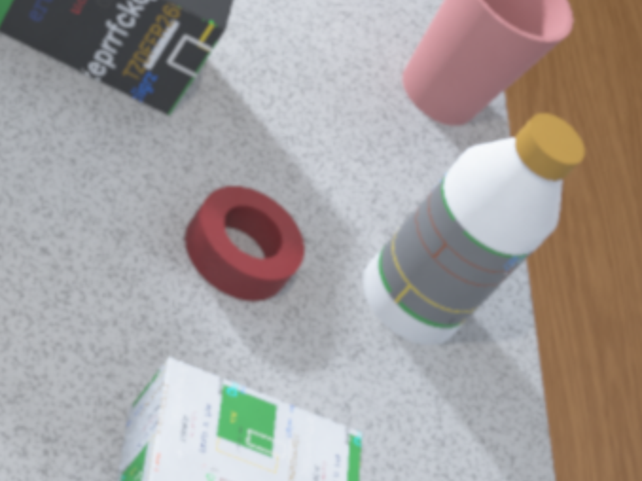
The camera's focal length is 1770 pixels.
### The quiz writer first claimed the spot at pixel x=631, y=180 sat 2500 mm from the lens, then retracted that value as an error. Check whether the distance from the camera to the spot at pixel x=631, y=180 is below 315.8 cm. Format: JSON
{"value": true}

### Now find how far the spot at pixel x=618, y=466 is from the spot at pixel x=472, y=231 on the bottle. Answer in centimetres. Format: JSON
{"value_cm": 116.7}

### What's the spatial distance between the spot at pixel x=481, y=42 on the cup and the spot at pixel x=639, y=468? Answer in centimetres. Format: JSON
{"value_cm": 109.5}

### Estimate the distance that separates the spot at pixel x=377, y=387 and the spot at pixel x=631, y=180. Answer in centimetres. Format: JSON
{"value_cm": 148.5}

